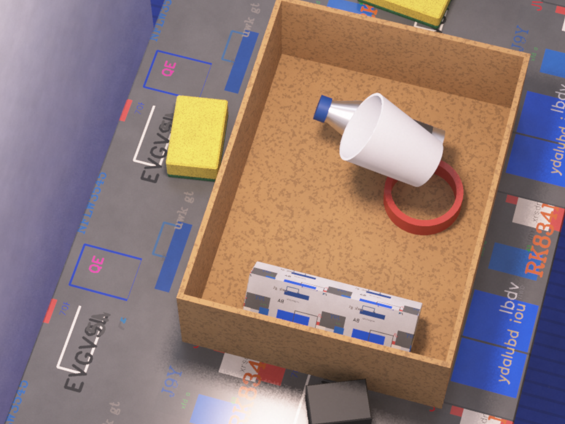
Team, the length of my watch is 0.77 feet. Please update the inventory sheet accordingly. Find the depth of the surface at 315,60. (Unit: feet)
About 7.3 feet

